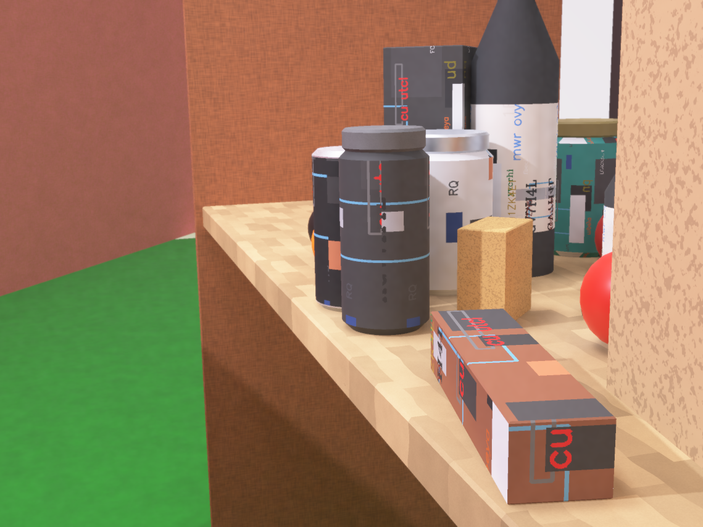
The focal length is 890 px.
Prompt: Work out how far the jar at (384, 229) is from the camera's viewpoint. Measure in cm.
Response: 59.2 cm.

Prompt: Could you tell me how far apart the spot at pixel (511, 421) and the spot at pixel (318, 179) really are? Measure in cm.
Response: 34.1 cm.

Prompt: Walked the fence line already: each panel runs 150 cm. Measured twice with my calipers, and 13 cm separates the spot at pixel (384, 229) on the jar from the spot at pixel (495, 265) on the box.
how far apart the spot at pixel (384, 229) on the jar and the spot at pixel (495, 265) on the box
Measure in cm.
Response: 13 cm.

